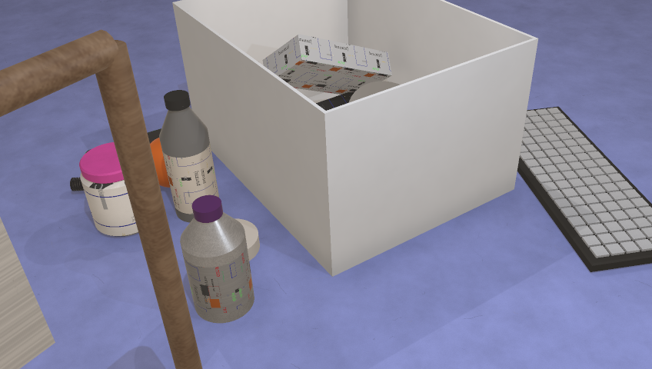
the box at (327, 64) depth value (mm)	893
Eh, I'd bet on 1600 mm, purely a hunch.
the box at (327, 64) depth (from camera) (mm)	893
